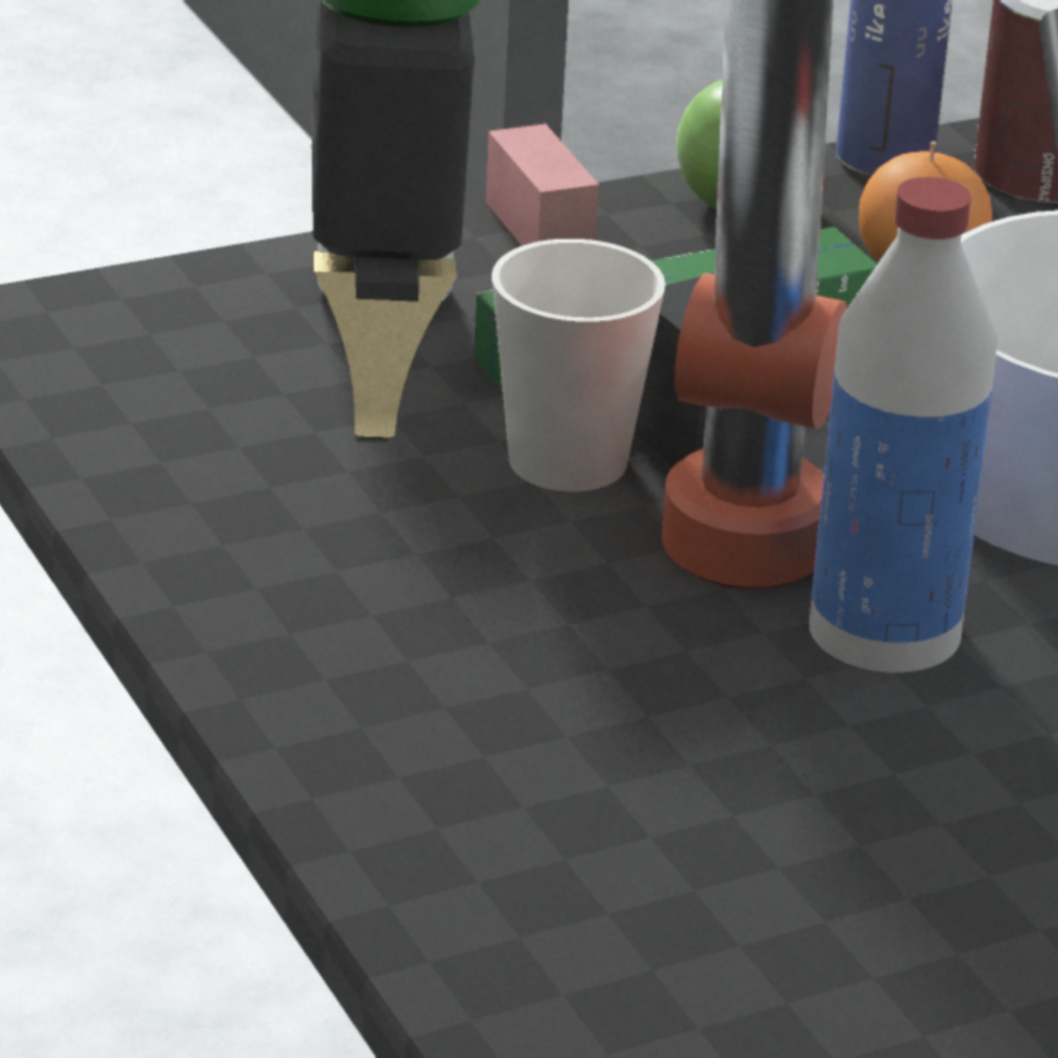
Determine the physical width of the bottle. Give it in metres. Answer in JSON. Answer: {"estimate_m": 0.06}
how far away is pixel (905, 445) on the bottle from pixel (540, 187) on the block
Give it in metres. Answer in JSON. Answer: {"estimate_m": 0.39}
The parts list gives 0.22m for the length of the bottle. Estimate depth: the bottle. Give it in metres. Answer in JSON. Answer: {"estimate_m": 1.58}
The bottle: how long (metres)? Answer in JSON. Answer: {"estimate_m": 0.22}
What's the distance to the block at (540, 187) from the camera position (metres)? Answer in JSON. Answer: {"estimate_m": 1.91}
